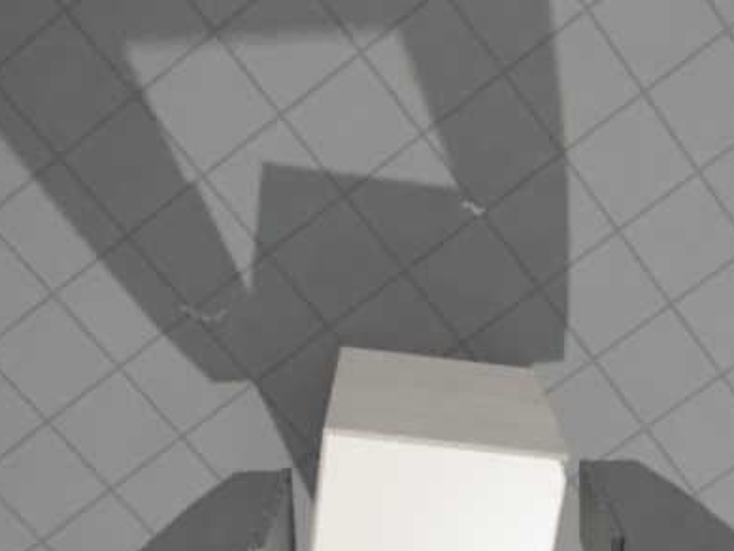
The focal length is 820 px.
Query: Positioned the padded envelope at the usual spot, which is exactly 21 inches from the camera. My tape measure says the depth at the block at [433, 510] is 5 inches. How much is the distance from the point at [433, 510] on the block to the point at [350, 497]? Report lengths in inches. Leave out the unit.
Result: 0.5
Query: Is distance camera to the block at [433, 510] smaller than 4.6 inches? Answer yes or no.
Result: No.
